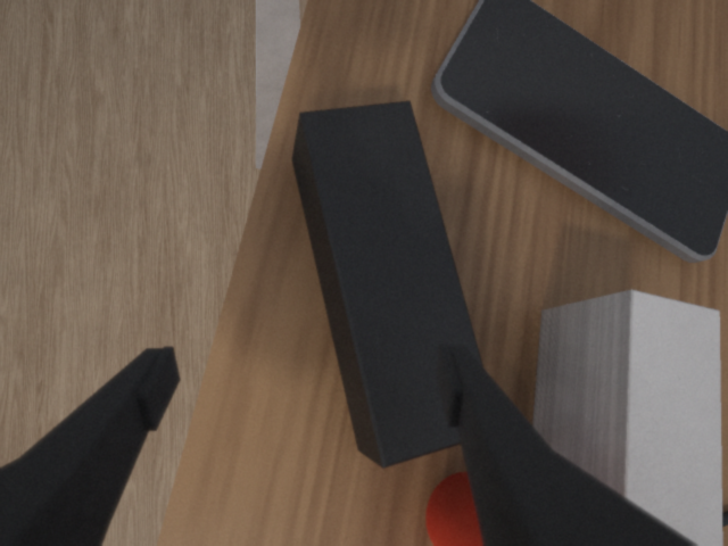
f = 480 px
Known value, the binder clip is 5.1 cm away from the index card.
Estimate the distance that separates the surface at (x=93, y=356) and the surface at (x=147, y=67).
62.8 cm

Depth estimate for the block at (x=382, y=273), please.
15.4 cm

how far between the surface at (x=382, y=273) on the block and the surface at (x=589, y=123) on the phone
13.8 cm

